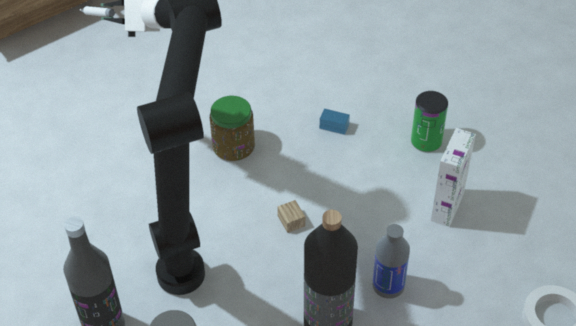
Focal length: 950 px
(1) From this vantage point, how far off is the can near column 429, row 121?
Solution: 6.3 ft
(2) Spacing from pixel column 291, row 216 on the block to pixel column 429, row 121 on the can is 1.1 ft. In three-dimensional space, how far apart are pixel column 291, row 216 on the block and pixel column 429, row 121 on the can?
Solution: 1.1 ft
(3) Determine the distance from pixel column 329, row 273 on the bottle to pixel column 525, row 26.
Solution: 3.2 ft
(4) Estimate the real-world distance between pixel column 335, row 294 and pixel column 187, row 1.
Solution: 1.7 ft
